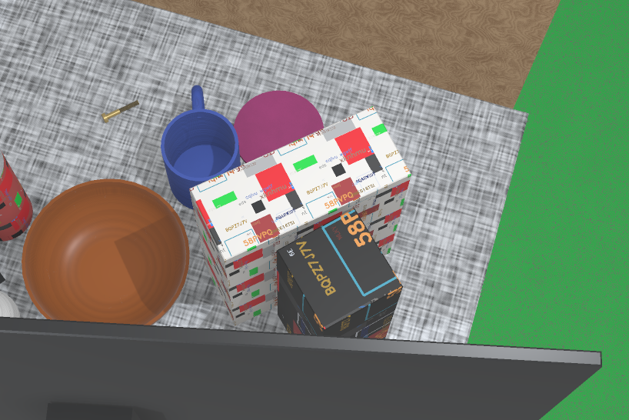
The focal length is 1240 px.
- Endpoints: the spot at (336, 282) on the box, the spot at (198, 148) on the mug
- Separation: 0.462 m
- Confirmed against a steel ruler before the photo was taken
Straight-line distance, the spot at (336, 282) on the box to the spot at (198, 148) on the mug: 0.462 m.
